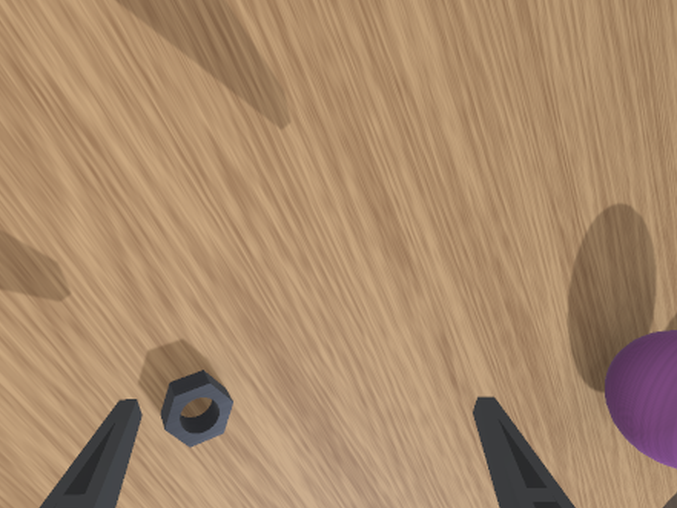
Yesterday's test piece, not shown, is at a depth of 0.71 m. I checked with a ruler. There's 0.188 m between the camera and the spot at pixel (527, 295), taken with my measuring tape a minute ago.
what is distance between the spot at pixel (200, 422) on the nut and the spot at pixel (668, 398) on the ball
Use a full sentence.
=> The direct distance between the spot at pixel (200, 422) on the nut and the spot at pixel (668, 398) on the ball works out to 0.169 m.
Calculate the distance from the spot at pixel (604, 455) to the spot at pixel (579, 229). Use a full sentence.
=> The spot at pixel (604, 455) and the spot at pixel (579, 229) are 0.122 m apart.
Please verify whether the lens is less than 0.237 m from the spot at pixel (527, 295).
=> Yep.
